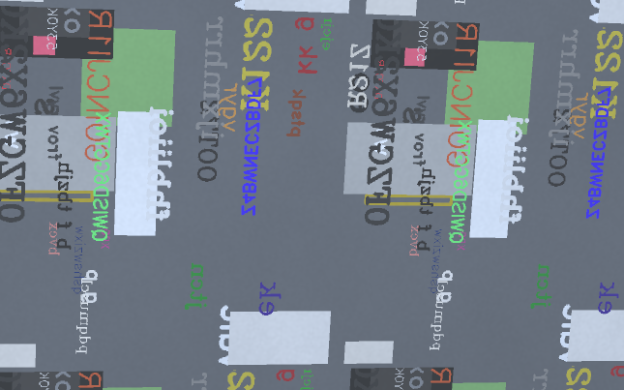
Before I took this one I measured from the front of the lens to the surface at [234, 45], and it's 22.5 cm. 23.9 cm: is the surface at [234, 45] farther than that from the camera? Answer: no
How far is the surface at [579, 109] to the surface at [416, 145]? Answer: 2.4 cm
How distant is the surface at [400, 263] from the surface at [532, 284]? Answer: 2 cm
